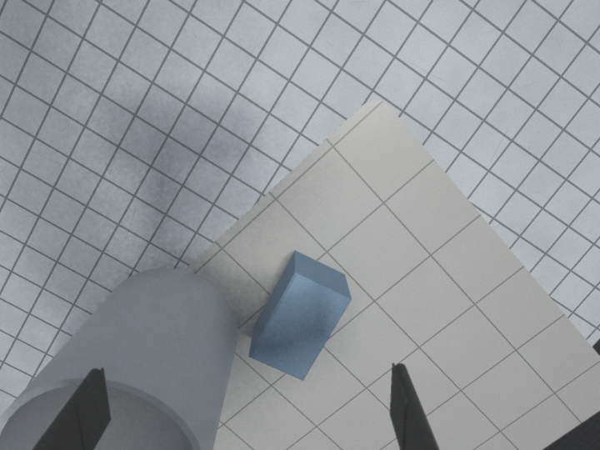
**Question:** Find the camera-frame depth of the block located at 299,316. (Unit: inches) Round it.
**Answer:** Around 10 inches.

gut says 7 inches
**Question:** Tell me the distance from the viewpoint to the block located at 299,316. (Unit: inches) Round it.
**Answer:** Around 10 inches.

